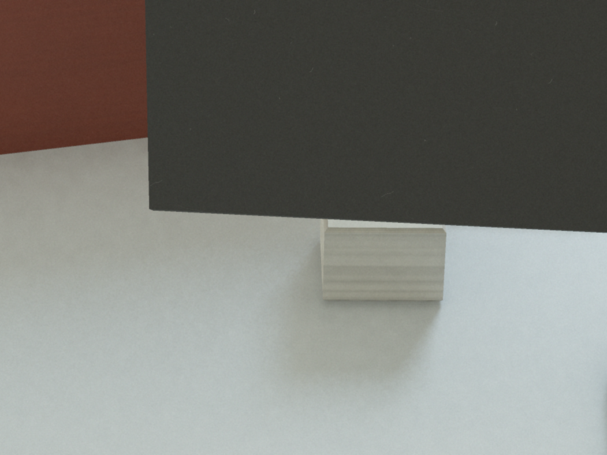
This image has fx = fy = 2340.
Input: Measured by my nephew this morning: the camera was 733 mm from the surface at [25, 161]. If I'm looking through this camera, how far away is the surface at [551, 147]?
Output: It's 539 mm away.
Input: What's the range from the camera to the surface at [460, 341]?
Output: It's 646 mm away.
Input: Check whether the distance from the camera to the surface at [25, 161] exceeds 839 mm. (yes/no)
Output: No.
